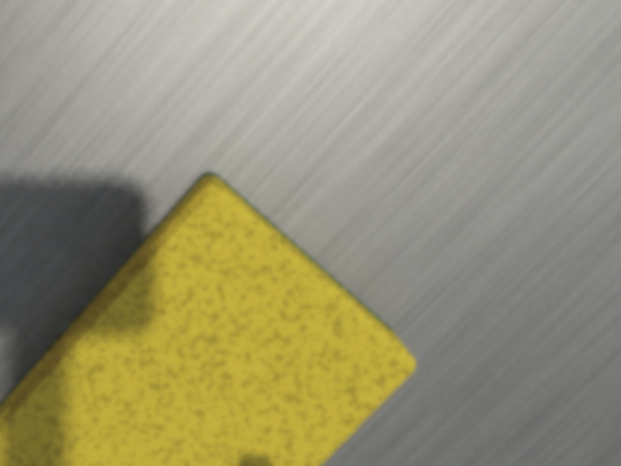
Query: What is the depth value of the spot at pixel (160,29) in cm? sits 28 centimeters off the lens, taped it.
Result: That's 28 centimeters.
